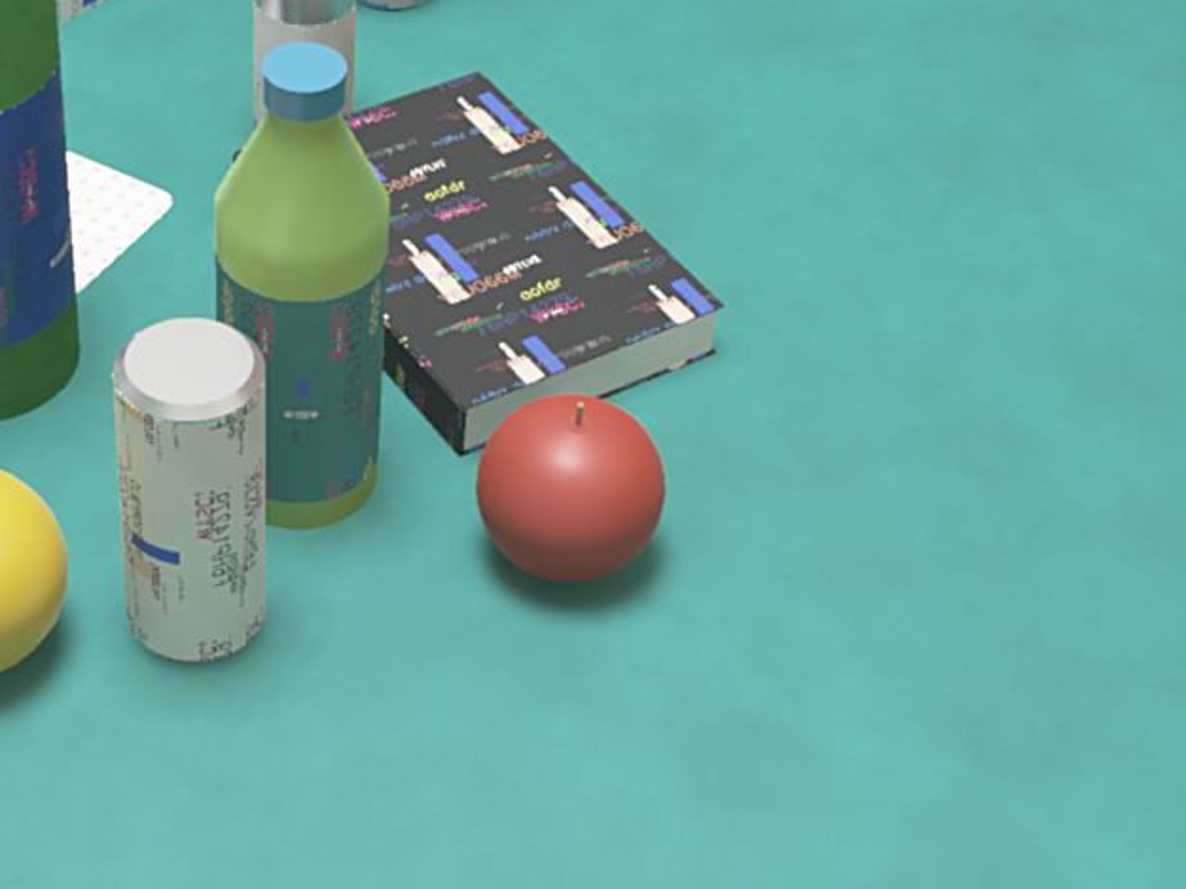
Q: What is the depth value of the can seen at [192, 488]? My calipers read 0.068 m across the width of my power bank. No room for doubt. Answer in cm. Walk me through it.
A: True size ≈ 5.1 cm
Endpoints: (120, 490), (264, 490)
Size in the image = 264 - 120 = 144 px
Focal length ≈ 2450 px
Depth = focal length × true size / size in the image = 2450 × 5.1 / 144 = 86.8 cm
